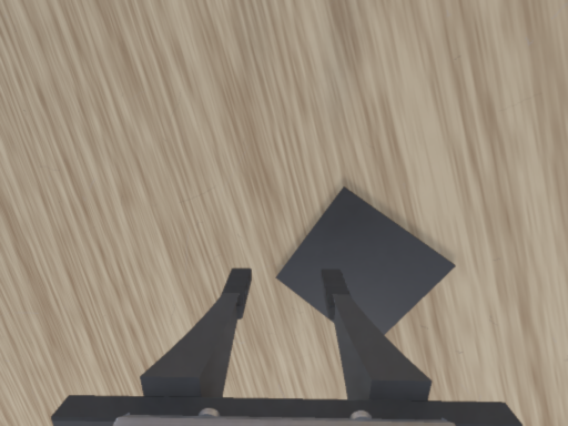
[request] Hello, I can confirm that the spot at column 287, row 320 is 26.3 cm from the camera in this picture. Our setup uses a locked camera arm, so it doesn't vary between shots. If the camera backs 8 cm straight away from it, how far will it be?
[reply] 34.3 cm.
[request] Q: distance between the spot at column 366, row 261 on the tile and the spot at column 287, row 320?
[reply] About 10.2 cm.
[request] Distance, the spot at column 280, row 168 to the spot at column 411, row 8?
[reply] About 14.9 cm.
